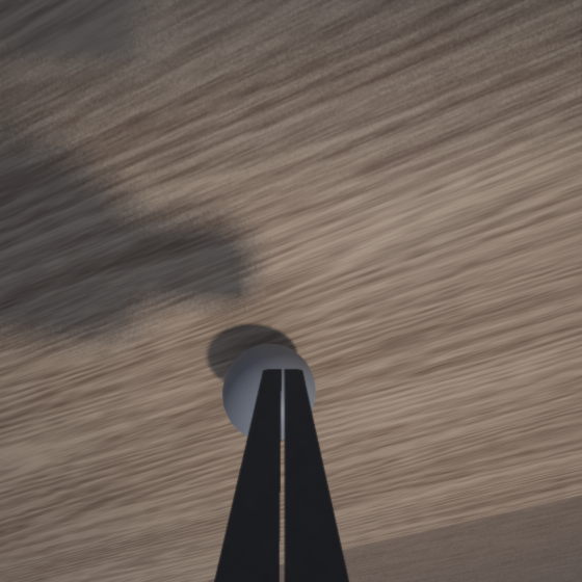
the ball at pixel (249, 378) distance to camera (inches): 5.2
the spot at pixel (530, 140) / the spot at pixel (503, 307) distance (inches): 3.1
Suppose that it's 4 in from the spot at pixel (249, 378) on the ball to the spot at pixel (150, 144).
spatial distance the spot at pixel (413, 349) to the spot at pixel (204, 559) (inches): 10.4
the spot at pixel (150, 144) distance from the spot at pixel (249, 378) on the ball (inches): 4
